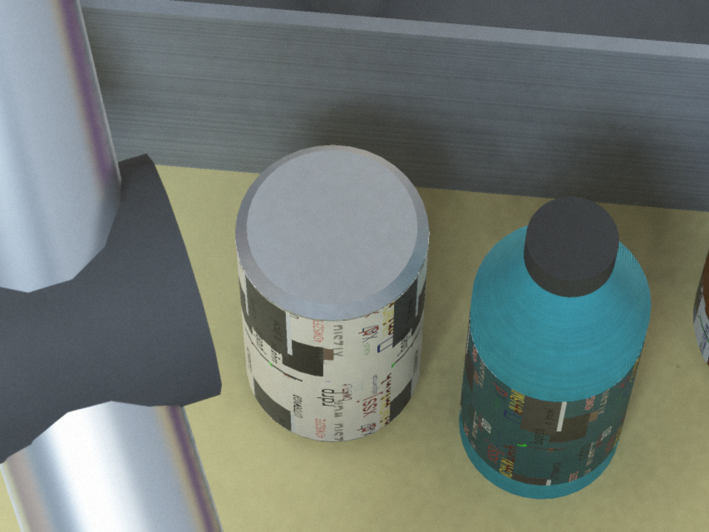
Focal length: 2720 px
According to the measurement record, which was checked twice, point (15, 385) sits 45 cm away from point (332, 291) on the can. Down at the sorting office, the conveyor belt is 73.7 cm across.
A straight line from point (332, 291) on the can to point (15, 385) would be 45 cm long.
